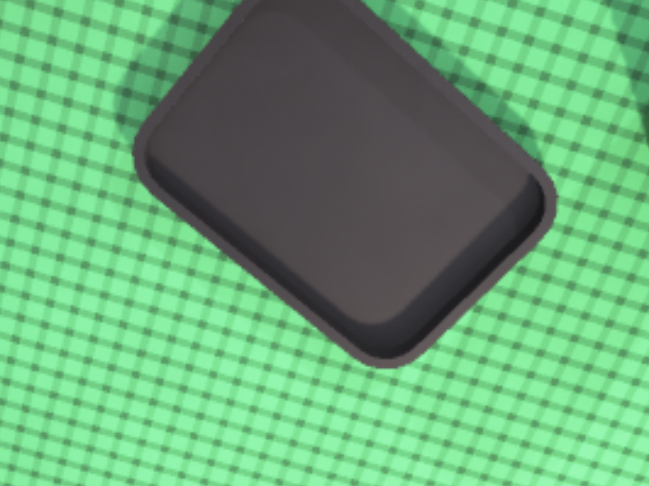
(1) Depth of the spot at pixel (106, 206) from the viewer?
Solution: 15.2 inches
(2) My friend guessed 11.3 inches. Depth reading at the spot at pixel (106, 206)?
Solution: 15.2 inches
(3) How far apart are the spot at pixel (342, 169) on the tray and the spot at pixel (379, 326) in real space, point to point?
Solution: 3 inches
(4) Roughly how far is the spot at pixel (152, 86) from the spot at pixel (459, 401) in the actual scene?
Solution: 8.1 inches
